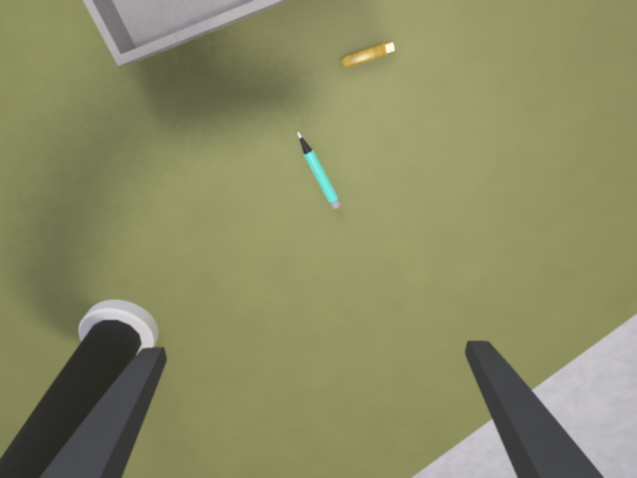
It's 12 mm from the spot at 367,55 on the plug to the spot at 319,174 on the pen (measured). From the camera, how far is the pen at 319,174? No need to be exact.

40cm or so.

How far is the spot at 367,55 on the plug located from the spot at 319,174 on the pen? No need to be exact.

12 mm can't be right. It looks like about 12cm.

